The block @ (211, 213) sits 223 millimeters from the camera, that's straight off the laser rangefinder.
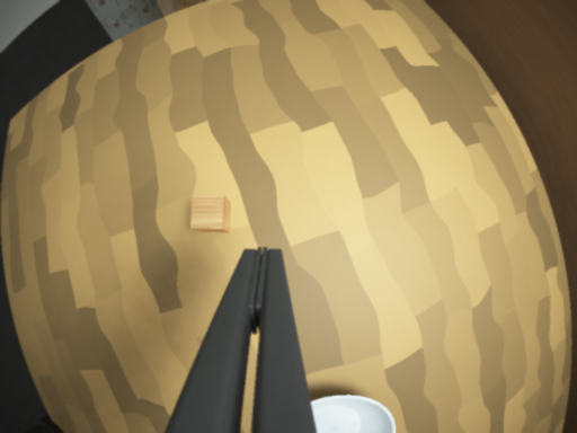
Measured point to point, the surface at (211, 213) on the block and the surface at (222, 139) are 94 millimeters apart.
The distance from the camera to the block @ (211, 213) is 223 millimeters.
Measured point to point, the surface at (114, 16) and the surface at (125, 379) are 1805 millimeters apart.
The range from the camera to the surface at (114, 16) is 963 millimeters.
